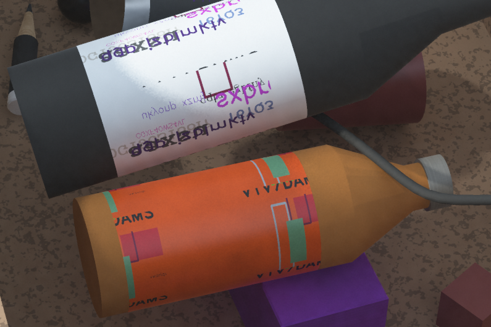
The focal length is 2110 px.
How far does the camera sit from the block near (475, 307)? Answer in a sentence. Along the camera's viewing axis, the block near (475, 307) is 1211 millimeters out.
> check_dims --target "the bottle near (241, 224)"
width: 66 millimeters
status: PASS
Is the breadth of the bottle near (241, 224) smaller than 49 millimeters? Nope
